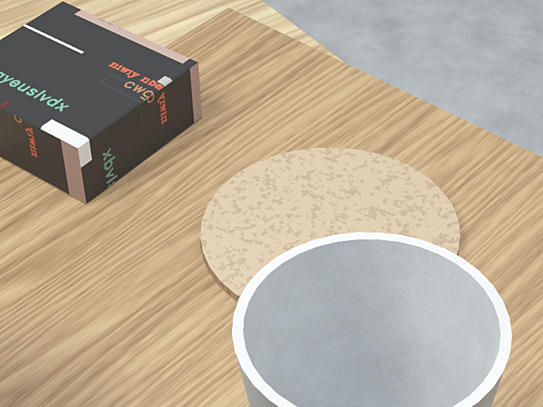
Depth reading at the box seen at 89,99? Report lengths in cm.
55.5cm from the camera.
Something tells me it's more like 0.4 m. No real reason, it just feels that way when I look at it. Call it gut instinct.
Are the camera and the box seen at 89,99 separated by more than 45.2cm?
Yes
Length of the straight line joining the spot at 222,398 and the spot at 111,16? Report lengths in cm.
Straight line: 25.6cm.
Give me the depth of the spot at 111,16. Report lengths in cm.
Around 66.2cm.
